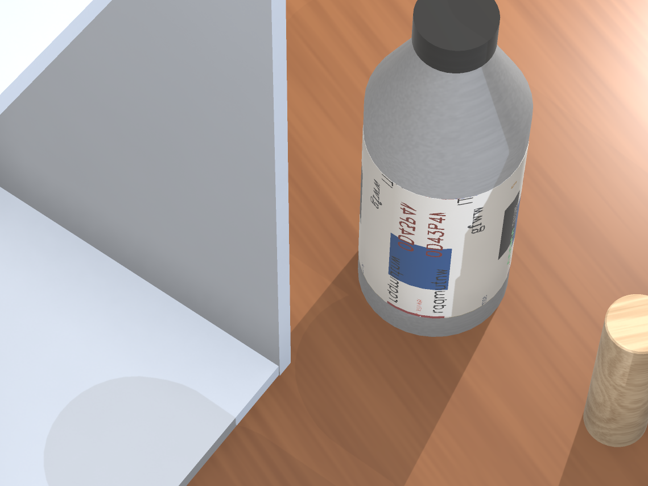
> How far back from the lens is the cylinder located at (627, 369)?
~82 centimeters.
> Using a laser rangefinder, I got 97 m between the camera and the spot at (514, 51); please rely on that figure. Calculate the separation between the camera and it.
That 97 m doesn't fit this picture. I'd estimate 97.4 centimeters.
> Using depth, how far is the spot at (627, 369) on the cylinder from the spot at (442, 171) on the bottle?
~10.2 centimeters.
